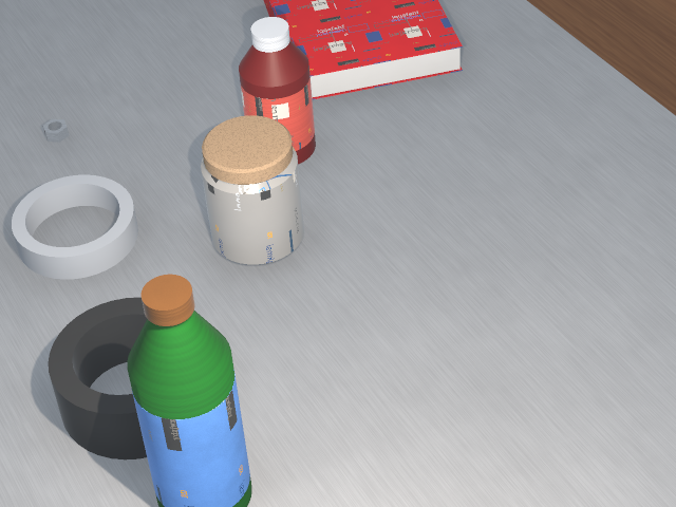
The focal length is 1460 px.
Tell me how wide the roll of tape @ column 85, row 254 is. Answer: 9.6 centimetres
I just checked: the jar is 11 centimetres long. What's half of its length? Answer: 5.5 centimetres
